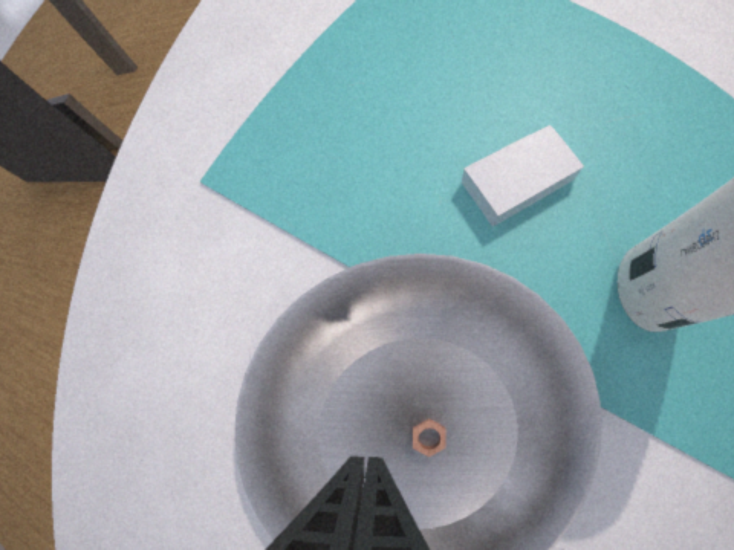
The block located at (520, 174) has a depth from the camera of 8 in.
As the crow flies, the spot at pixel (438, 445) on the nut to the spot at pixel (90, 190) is 75 in.
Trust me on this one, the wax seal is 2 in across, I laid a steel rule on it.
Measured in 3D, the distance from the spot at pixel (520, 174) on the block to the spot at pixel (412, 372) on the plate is 5 in.
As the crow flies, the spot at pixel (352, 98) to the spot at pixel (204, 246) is 5 in.
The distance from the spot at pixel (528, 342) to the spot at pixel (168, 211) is 9 in.
